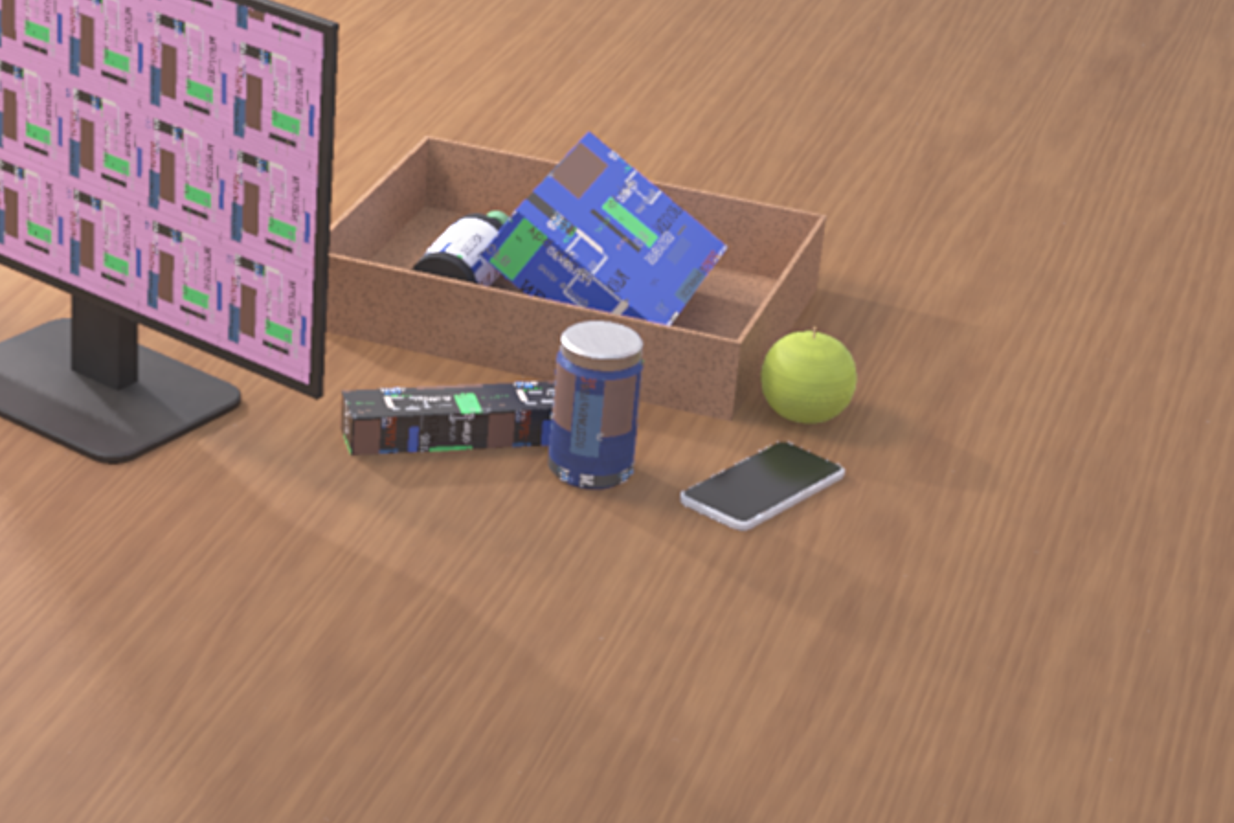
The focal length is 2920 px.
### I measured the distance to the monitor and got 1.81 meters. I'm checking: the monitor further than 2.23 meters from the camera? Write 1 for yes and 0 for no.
0

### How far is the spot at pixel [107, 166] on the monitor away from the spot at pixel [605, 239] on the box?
Approximately 0.36 meters

